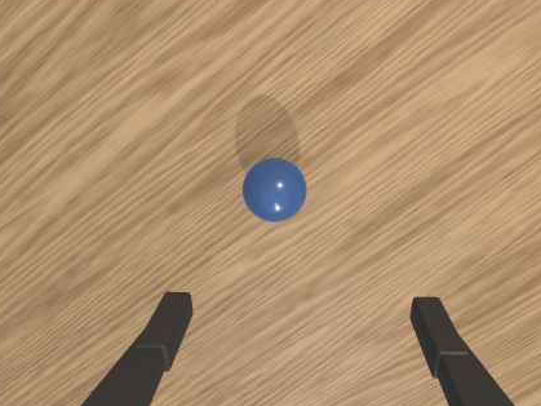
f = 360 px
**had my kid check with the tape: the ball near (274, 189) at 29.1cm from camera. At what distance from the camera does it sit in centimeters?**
29.1

